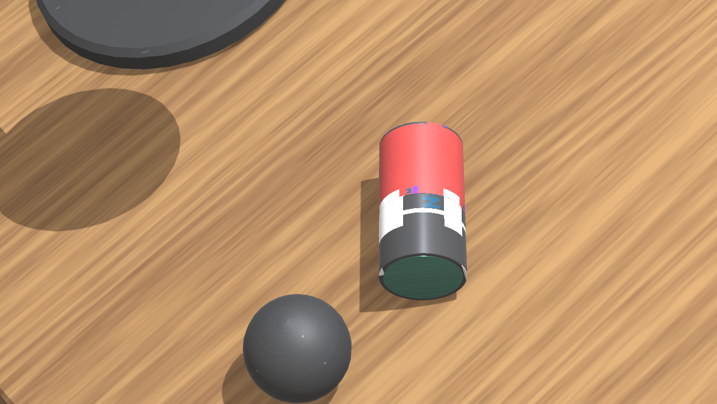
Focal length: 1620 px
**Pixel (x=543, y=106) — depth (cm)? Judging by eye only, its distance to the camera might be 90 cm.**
65.7 cm.

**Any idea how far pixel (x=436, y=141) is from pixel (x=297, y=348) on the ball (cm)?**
10.2 cm.

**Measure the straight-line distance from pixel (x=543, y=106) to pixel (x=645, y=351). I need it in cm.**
12.1 cm.

